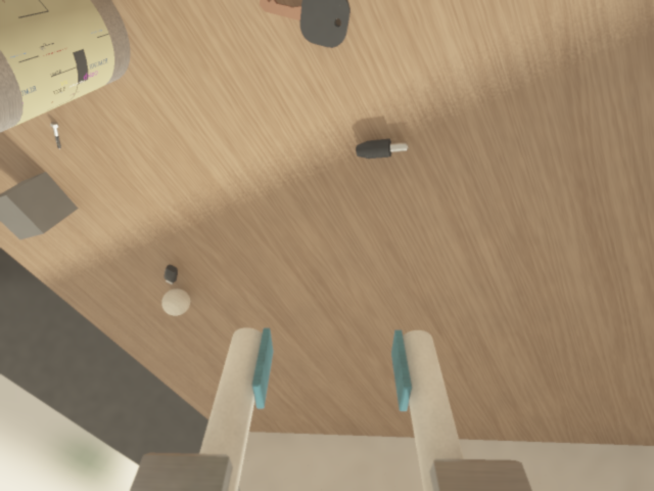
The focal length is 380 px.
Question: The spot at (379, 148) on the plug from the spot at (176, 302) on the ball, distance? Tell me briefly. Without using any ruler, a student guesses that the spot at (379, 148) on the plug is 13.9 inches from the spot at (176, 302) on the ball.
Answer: Roughly 10.7 inches in a straight line.

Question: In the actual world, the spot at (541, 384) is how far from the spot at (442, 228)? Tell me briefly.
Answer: 7.4 inches or so.

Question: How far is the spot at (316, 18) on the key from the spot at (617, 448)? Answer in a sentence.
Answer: My estimate is 17.6 inches.

